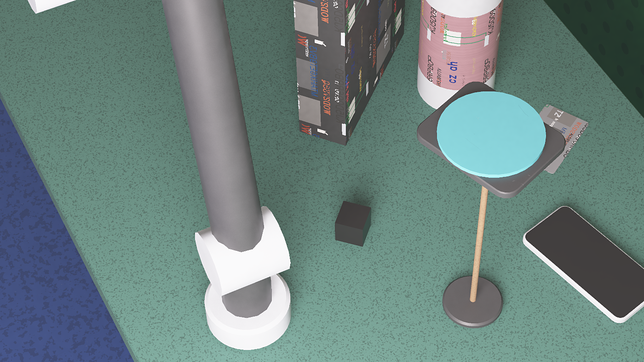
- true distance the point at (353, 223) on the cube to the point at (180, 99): 0.28 m
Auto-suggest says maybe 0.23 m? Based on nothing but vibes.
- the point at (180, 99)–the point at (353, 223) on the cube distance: 0.28 m
